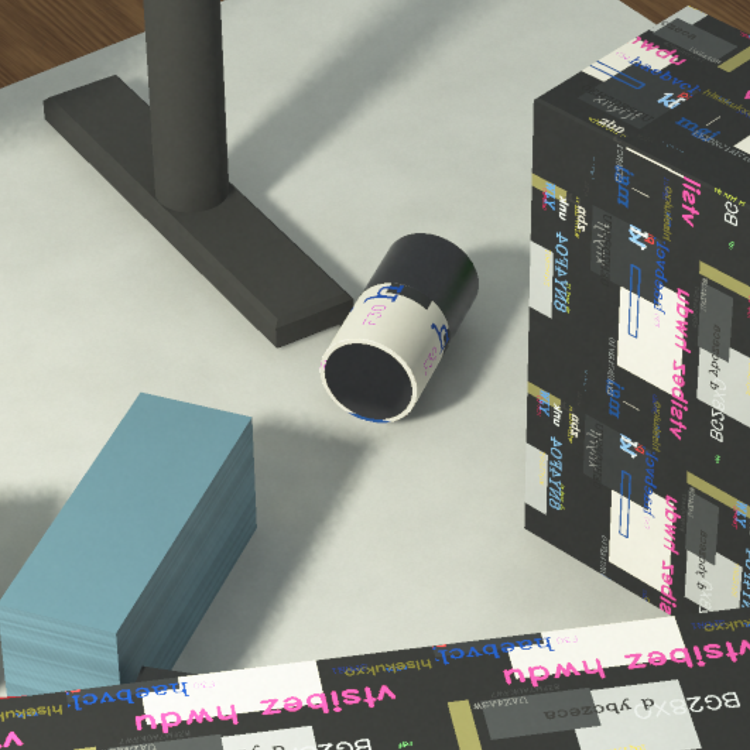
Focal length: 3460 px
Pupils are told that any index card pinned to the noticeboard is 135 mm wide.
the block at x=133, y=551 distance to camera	991 mm
